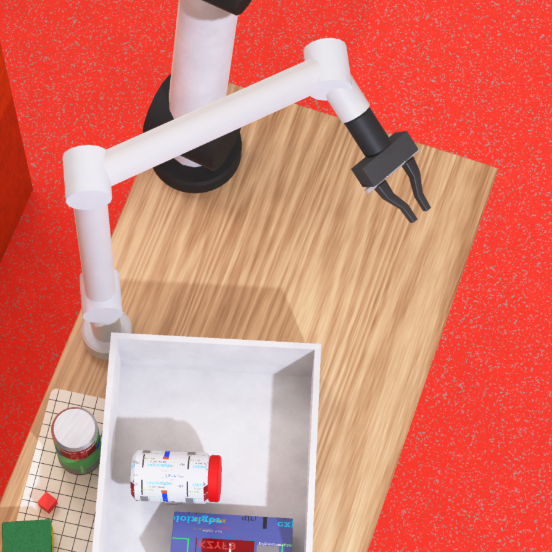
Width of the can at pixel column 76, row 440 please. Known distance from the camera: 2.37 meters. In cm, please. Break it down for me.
Depth = 237.0 cm (your figure)
Endpoints: (55, 446), (99, 435)
Apparent span = √((99 - 55)² + (446 - 435)²) = 45 px
Focal length ≈ 1960 px
True span = depth · apparent span / focal length = 237.0 · 45 / 1960 = 5.4 cm
